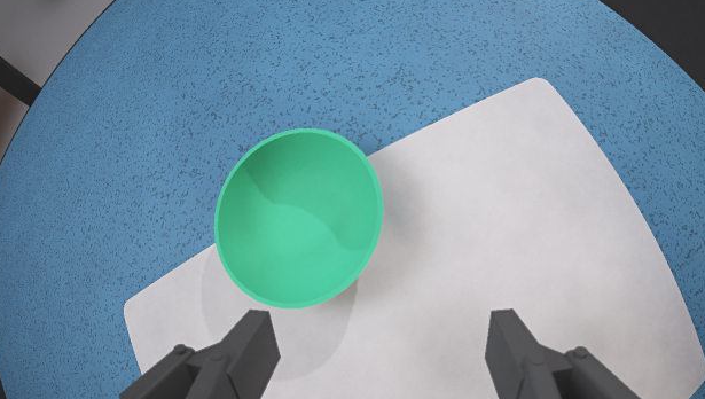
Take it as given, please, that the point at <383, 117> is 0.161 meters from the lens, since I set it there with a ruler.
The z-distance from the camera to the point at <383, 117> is 0.161 meters.
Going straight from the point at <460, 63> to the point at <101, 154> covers 0.284 meters.
